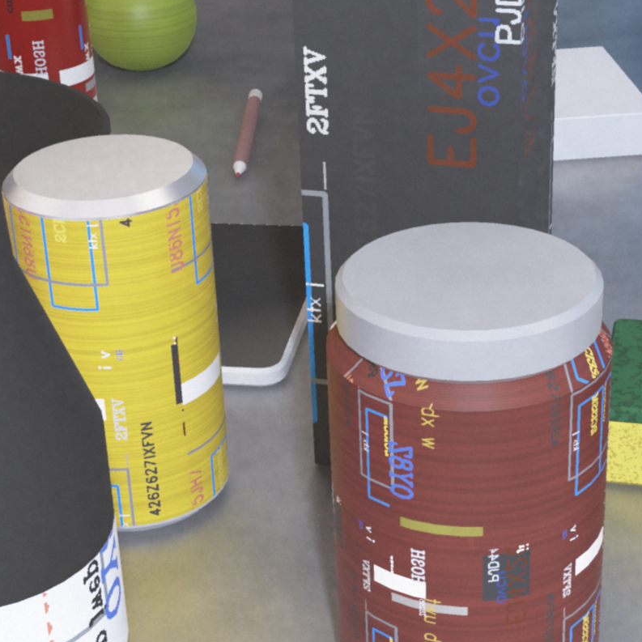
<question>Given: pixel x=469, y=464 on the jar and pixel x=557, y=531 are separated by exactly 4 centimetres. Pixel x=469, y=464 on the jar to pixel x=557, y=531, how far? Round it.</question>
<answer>Straight line: 4 centimetres.</answer>
